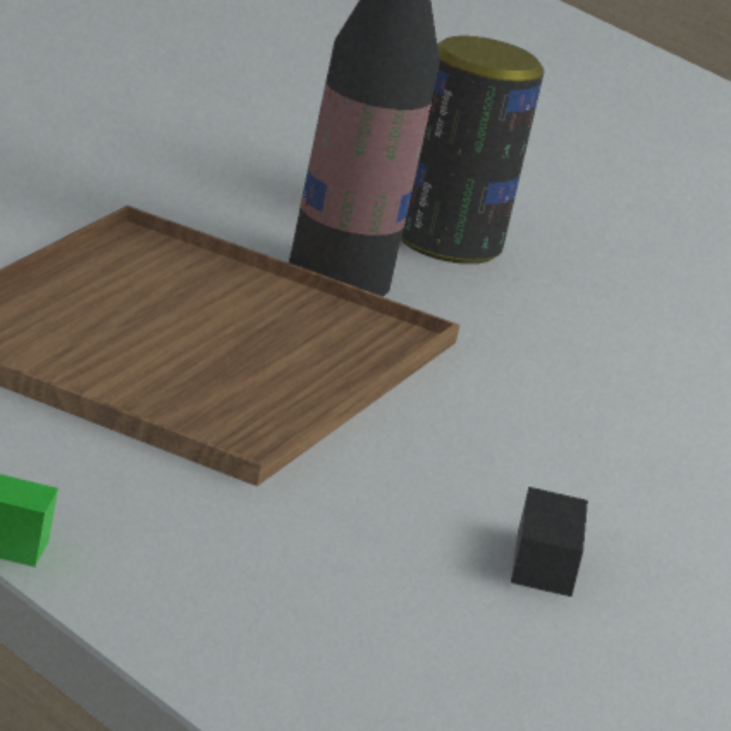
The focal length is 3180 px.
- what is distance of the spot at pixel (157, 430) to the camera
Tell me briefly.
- It's about 1.56 metres away.
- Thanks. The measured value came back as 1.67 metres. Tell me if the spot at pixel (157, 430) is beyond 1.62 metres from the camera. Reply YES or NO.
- YES.
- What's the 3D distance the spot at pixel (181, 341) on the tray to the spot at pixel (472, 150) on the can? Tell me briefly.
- 0.27 metres
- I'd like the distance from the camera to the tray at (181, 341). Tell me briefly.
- 1.8 metres from the camera.
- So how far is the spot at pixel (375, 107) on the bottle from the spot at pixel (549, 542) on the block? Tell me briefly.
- I get 0.37 metres.
